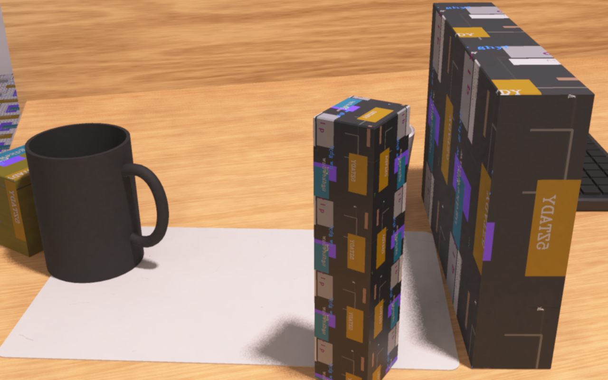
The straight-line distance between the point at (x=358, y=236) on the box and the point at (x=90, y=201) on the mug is 25.1 centimeters.
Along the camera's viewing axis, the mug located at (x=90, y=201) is 58 centimeters out.
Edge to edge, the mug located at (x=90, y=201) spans 10.6 centimeters.
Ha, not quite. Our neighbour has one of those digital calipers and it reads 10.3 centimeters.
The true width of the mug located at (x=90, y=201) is 10.3 centimeters.
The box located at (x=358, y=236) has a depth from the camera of 42 centimeters.
